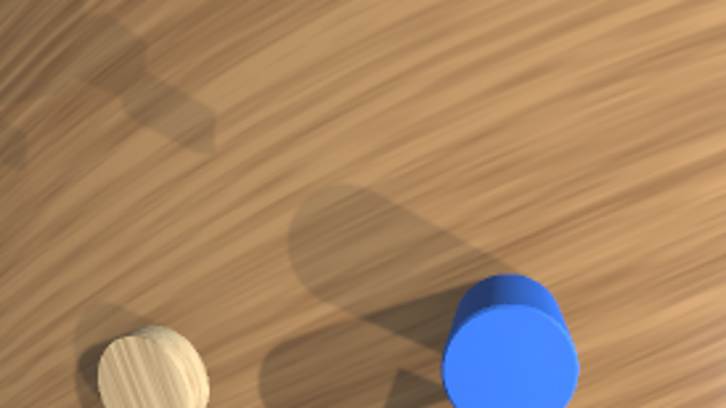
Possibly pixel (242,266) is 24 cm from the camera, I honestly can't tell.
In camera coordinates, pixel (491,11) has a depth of 25 cm.
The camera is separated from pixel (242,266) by 29 cm.
